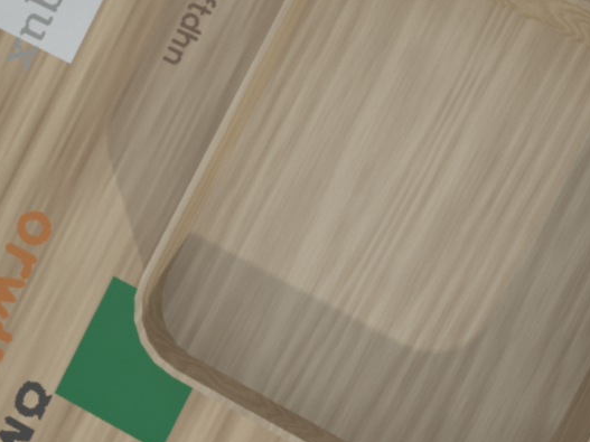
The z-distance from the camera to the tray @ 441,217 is 26 cm.
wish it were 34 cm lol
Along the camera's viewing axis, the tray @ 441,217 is 26 cm out.
